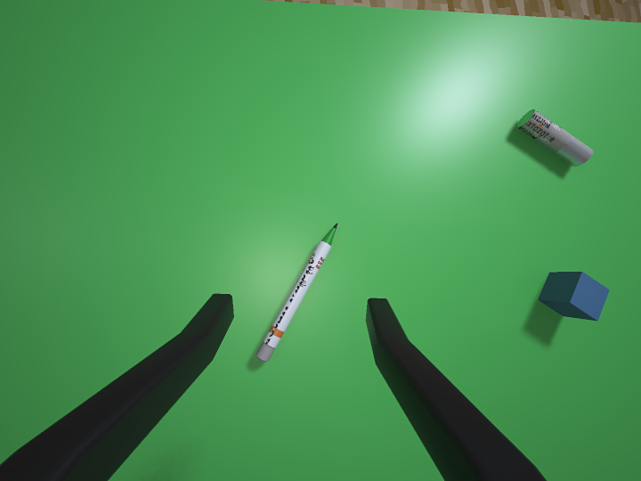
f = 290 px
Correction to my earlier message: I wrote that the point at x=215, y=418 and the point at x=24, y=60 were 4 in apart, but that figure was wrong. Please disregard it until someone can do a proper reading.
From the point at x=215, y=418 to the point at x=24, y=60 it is 11 in.
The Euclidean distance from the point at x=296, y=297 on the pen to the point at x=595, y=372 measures 11 in.
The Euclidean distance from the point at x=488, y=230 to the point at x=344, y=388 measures 7 in.
